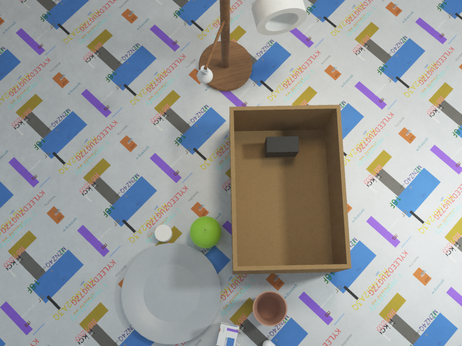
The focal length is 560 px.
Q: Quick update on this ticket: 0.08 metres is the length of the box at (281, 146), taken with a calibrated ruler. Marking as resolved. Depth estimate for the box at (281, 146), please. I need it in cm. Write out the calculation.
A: Real size ≈ 8.0 cm (from the question)
Opposite edges: (264, 147), (298, 146)
Size in the image = sqrt((298 - 264)^2 + (147 - 146)^2) = 34 px
Distance = focal length * real size / size in the image = 560 * 8.0 / 34 = 131.8 cm
